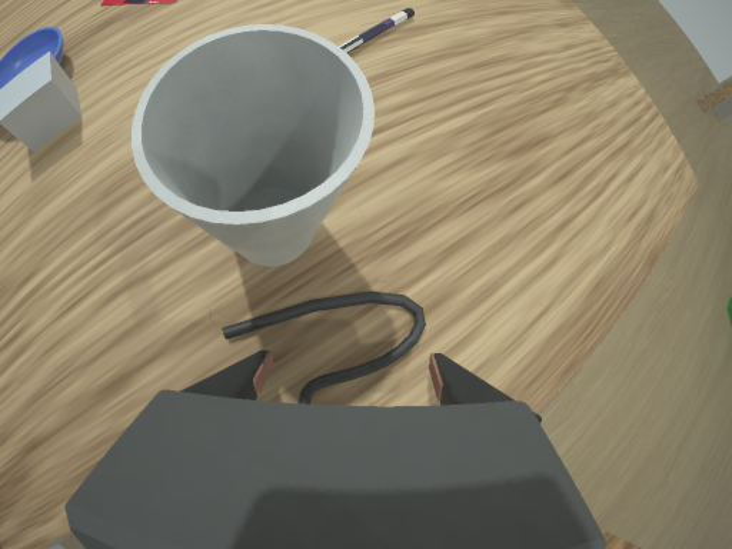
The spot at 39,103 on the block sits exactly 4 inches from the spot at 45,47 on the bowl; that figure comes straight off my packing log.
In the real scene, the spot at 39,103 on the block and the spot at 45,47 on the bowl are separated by 4 inches, point to point.
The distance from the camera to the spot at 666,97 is 52 inches.
